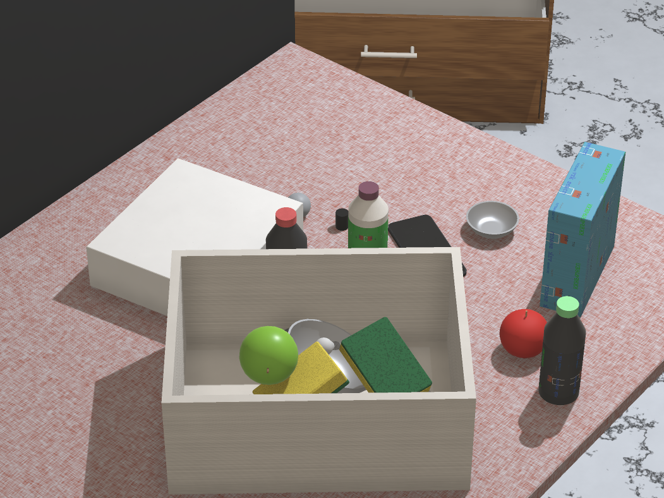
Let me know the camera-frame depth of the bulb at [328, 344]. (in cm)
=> 262
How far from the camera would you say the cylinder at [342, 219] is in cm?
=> 300
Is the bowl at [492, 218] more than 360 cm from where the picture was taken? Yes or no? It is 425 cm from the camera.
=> yes
